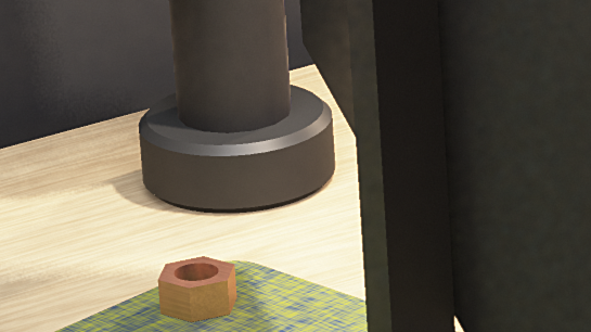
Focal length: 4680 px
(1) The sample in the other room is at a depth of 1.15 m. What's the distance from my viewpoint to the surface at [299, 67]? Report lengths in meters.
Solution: approximately 2.45 m
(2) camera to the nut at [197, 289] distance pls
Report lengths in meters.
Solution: approximately 2.11 m
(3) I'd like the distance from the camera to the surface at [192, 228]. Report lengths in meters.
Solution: approximately 2.22 m
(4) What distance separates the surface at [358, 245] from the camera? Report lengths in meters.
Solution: approximately 2.19 m
